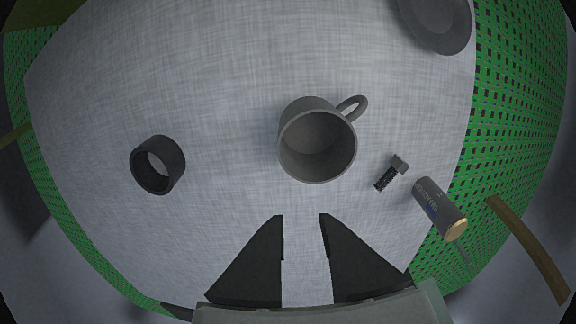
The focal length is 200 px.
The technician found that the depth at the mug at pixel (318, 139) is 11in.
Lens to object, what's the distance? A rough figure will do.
No need to estimate: it's 11in.
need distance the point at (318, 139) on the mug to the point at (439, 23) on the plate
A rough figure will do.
It comes to 11in.
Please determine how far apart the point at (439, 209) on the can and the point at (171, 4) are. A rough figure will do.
Straight line: 20in.
